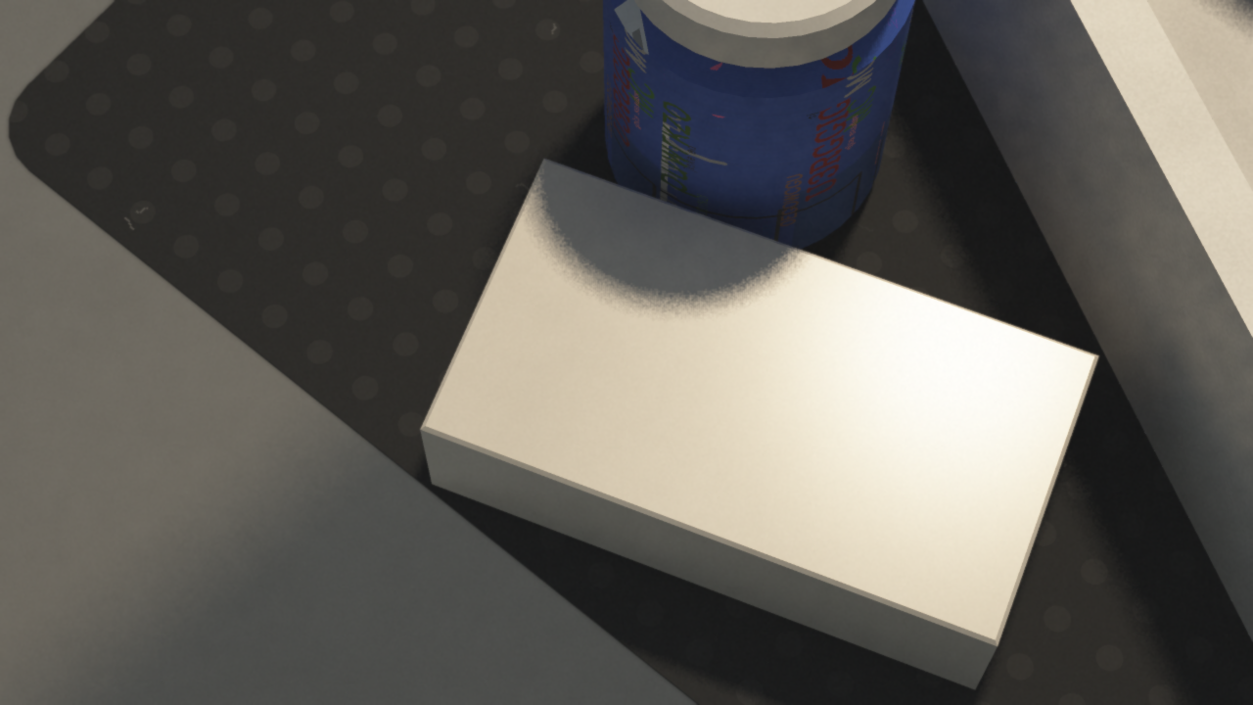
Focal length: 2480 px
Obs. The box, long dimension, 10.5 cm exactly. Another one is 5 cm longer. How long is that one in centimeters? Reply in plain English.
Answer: It works out to 15.5 cm.
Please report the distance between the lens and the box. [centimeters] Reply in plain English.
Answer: It's 42.9 cm away.
